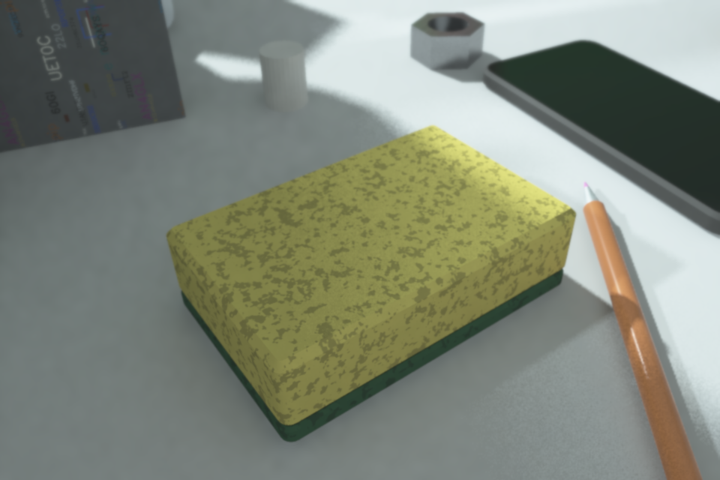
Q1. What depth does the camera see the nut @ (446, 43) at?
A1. 324 millimeters

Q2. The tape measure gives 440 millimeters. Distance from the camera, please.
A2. 440 millimeters

